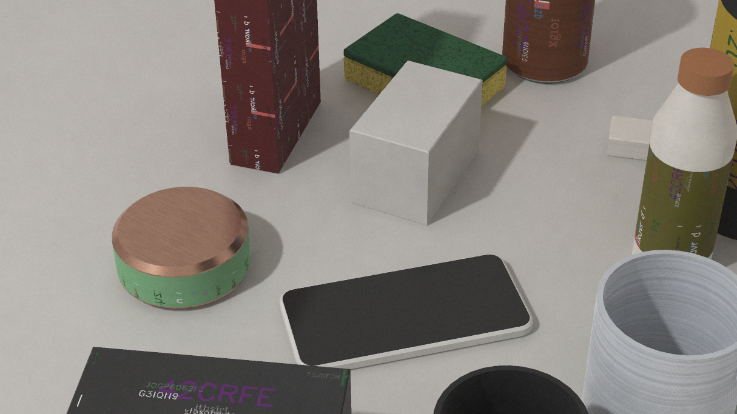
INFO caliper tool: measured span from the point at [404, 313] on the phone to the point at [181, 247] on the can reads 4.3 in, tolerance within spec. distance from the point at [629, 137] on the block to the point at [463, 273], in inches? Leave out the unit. 5.4
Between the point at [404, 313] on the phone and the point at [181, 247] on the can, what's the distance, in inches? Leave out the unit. 4.3
